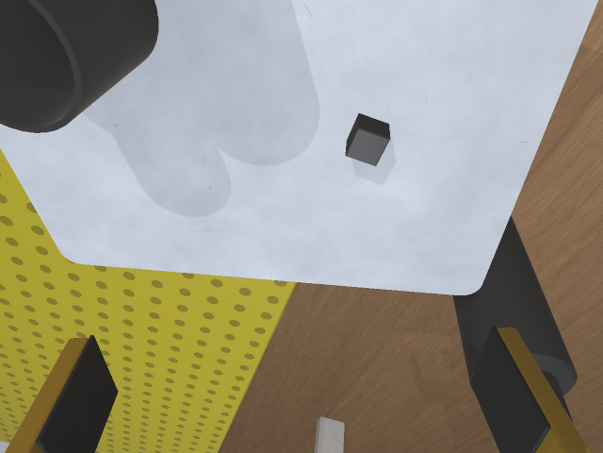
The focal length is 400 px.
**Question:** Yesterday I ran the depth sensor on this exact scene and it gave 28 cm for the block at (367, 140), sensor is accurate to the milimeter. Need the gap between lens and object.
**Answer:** 28 cm.

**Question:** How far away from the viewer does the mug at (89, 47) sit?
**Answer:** 20.1 cm.

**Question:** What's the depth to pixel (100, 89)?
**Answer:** 22.4 cm.

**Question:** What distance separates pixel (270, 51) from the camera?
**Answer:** 27.3 cm.

